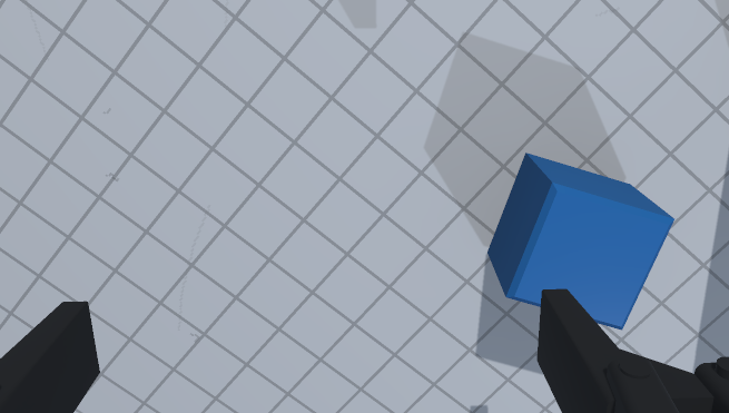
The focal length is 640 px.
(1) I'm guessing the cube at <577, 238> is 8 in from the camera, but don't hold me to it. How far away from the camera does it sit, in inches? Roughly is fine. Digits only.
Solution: 6
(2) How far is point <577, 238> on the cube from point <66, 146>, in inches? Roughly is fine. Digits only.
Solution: 6
